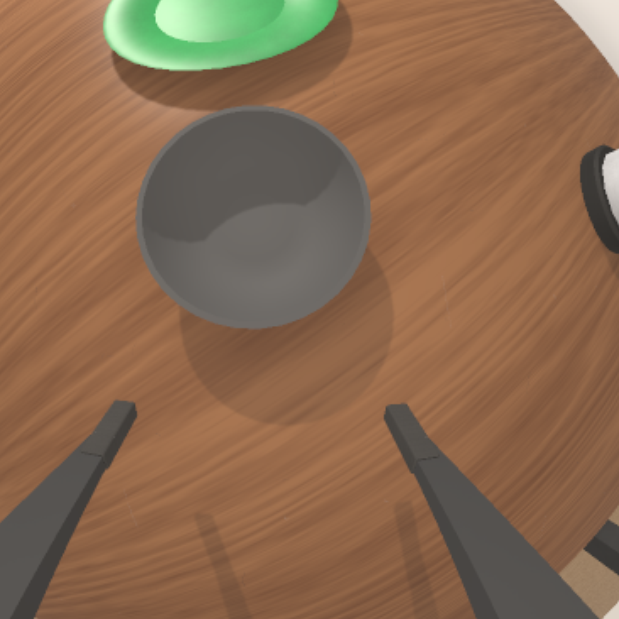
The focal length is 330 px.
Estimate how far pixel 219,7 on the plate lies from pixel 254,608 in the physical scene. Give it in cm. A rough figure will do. 42 cm
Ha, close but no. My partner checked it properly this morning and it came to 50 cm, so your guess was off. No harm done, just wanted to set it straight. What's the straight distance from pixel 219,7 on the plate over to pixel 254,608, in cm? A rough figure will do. 50 cm
